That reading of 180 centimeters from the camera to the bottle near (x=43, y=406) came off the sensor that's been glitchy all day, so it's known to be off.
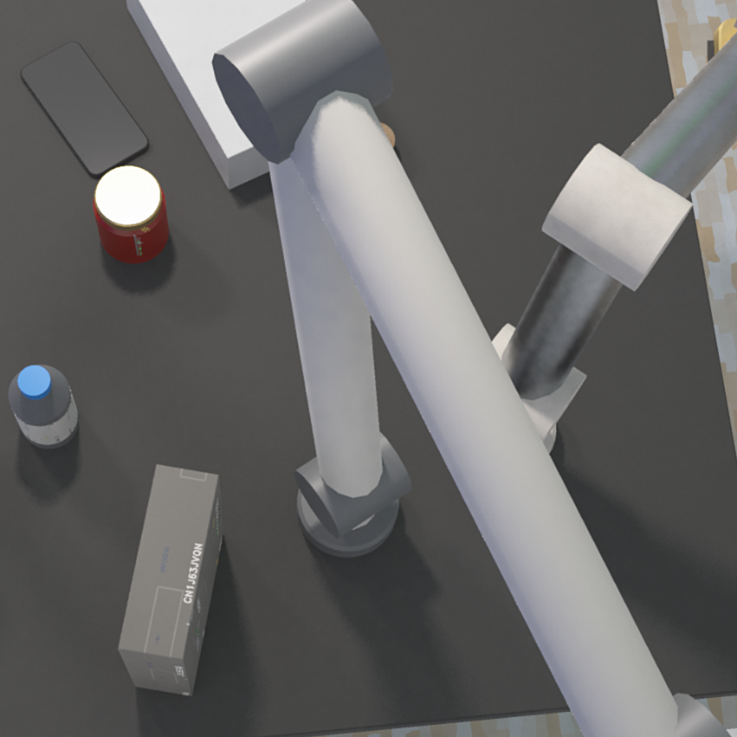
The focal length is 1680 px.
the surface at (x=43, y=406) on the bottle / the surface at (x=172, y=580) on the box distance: 26 centimeters
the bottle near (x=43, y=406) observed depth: 160.2 centimeters
